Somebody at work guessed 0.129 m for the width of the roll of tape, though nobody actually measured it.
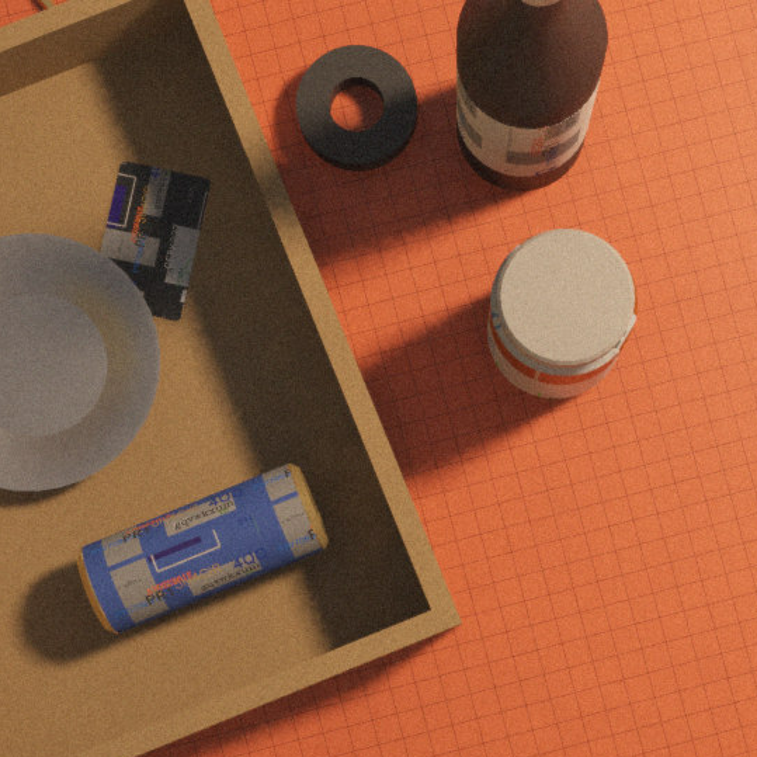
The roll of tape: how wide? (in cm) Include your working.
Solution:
Distance from the camera ≈ 120.8 cm
Opposite edges: (297, 108), (416, 108)
Size in the image = 416 - 297 = 119 px
Focal length ≈ 2090 px
Physical size = distance from the camera * size in the image / focal length = 120.8 * 119 / 2090 = 6.9 cm
